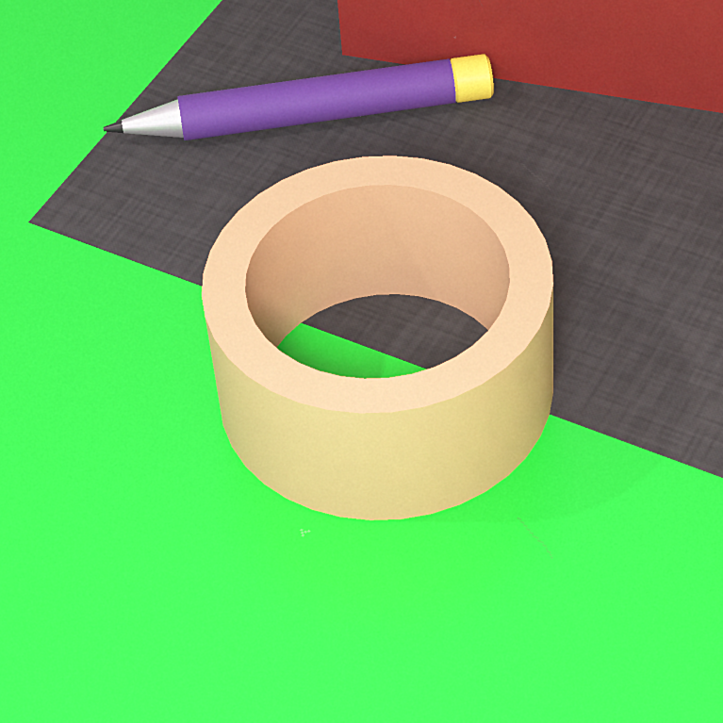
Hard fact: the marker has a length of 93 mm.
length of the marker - 93 mm
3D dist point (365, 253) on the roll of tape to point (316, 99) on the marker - 57 mm
